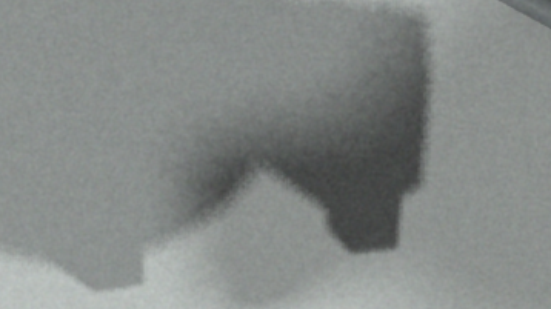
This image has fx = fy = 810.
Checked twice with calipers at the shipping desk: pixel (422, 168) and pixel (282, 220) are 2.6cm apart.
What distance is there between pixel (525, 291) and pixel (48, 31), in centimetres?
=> 9.7 cm
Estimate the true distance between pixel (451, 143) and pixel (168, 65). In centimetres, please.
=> 5 cm
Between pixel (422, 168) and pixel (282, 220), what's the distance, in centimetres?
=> 2.6 cm
